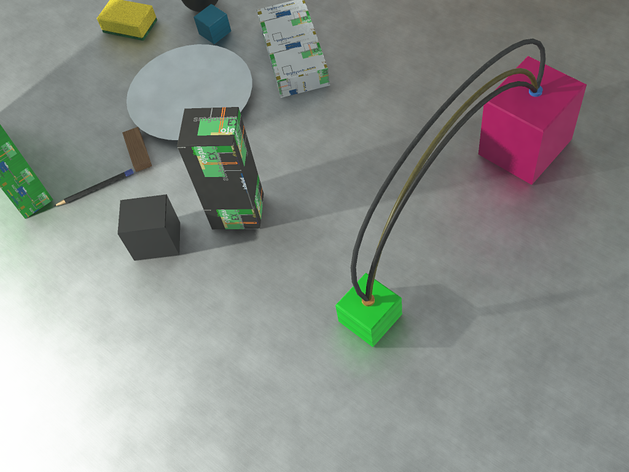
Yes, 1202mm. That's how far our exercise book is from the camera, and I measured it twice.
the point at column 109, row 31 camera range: 1392mm
